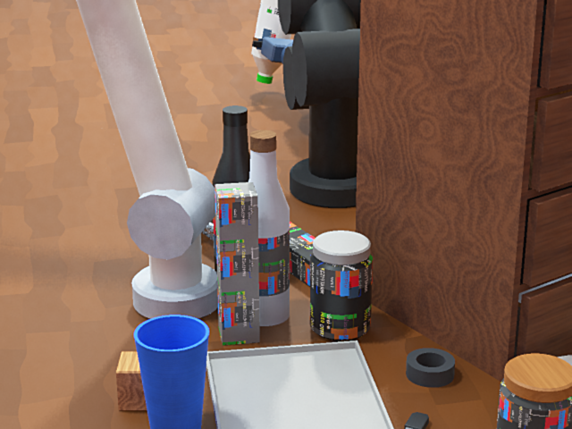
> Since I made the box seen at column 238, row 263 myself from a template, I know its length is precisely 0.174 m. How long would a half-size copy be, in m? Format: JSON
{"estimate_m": 0.087}
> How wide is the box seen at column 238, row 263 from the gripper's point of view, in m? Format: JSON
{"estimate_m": 0.042}
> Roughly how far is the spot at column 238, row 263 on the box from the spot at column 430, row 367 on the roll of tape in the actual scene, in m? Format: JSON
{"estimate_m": 0.223}
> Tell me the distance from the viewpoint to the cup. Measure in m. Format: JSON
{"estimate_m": 1.06}
